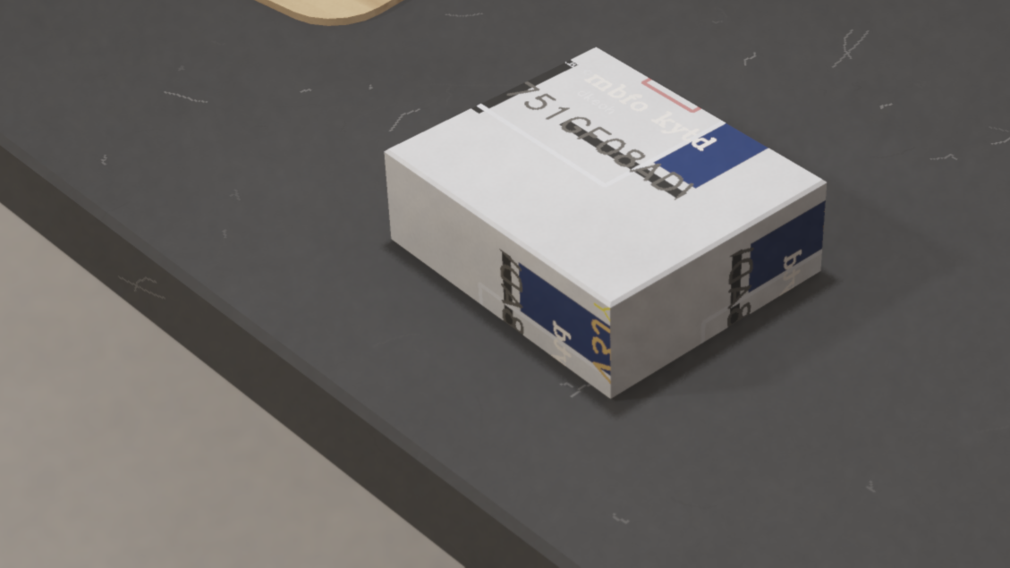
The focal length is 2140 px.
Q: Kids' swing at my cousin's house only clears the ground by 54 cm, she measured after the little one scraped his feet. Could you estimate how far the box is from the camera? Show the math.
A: Physical size ≈ 8.8 cm
Edges: (470, 109), (749, 313)
Size in pixels = √((749 - 470)² + (313 - 109)²) = 346 px
Depth = focal length × physical size / size in pixels = 2140 × 8.8 / 346 = 54.4 cm
